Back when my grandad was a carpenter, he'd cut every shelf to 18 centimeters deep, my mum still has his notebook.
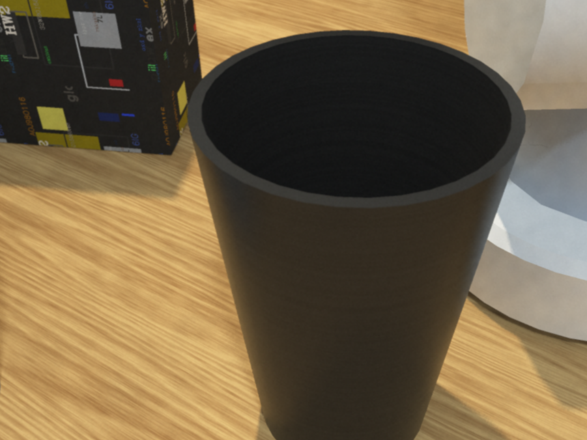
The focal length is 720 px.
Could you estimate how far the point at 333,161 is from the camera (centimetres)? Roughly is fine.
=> 21 centimeters
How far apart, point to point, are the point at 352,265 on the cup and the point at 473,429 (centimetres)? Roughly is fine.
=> 10 centimeters
